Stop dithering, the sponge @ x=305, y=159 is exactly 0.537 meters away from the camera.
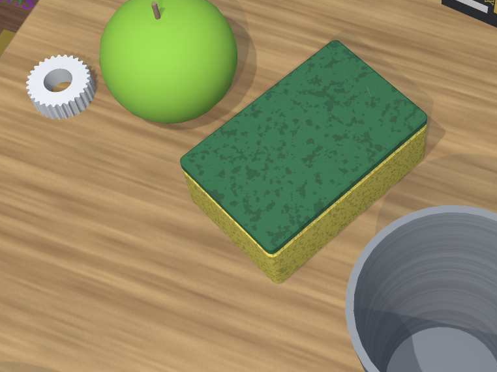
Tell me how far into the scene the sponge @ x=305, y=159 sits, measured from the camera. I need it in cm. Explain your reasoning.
Depth = 53.7 cm (from the question)
So the depth is 53.7 cm.
